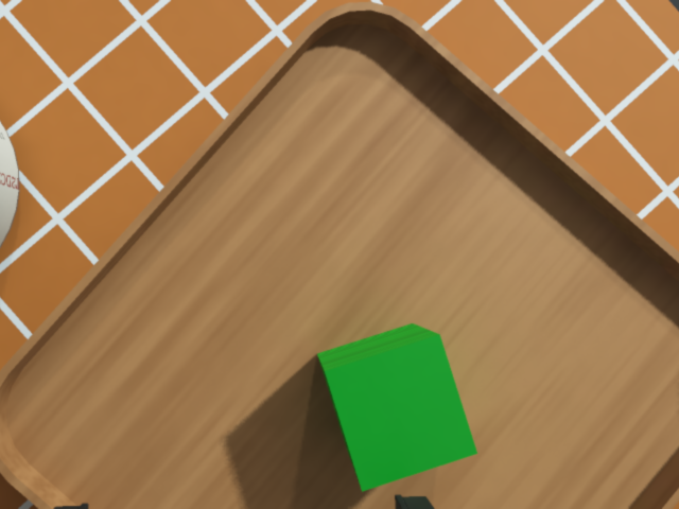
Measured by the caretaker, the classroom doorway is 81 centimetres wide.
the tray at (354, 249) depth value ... 18 centimetres
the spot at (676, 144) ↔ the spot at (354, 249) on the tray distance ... 12 centimetres
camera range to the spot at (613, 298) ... 19 centimetres
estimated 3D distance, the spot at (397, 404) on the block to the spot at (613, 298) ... 9 centimetres
